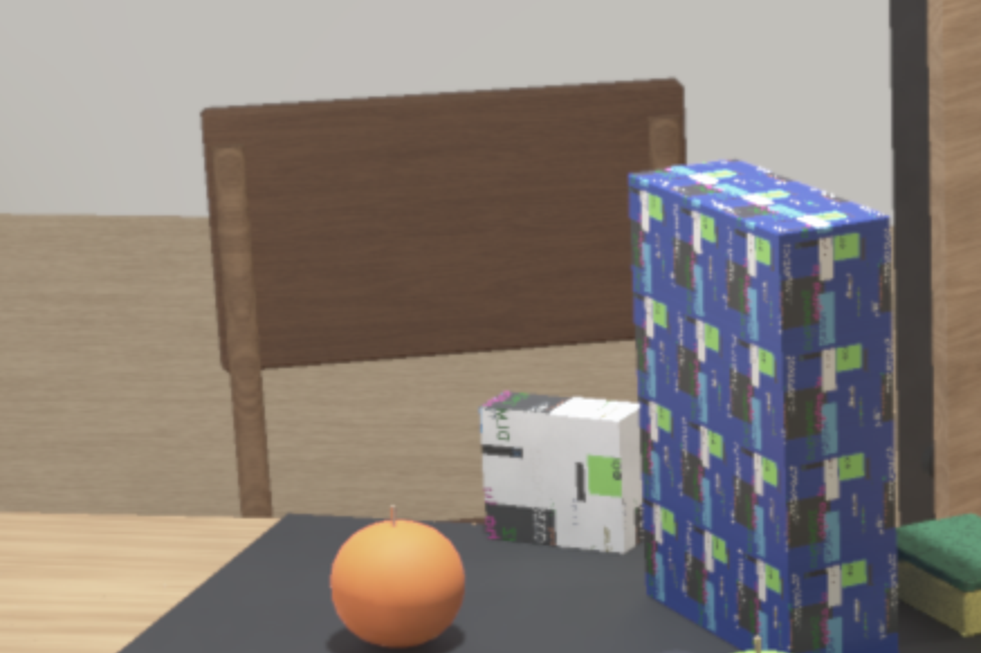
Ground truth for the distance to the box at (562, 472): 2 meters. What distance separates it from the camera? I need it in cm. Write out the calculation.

Depth = 200.0 cm (your figure)
Answer: 200.0 cm
